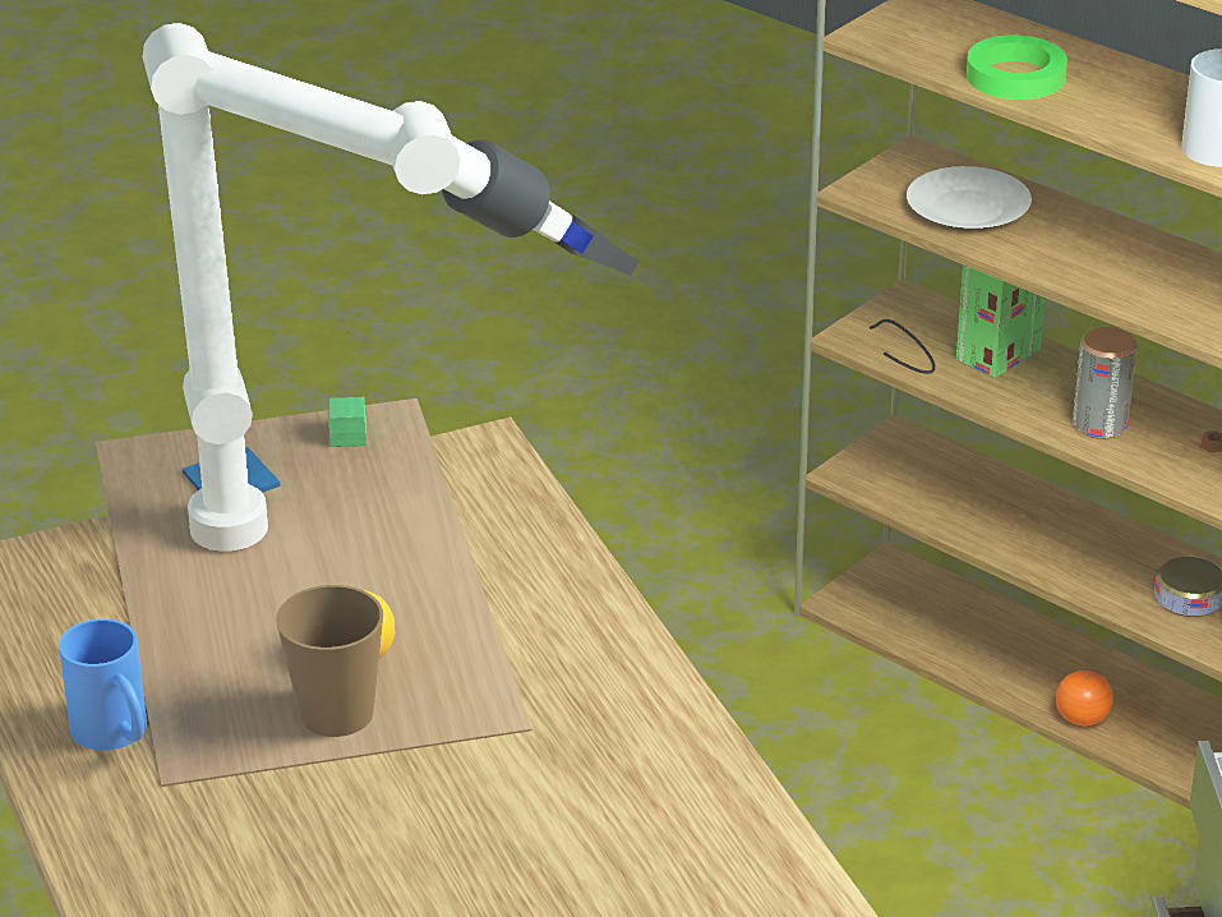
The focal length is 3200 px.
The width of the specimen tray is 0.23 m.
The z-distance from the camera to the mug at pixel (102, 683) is 2.65 m.
